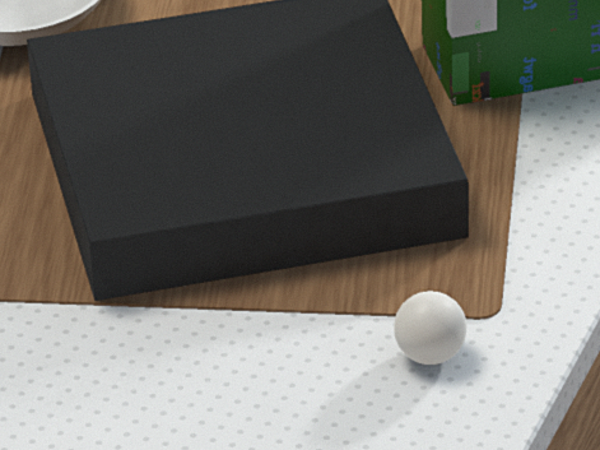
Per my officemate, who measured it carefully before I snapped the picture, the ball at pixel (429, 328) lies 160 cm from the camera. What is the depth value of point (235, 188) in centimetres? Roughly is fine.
The camera is 167 cm from point (235, 188).
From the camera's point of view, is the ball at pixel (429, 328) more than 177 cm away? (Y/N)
N
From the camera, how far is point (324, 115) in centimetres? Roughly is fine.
That's 171 cm.
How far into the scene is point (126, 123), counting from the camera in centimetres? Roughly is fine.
The depth is 171 cm.
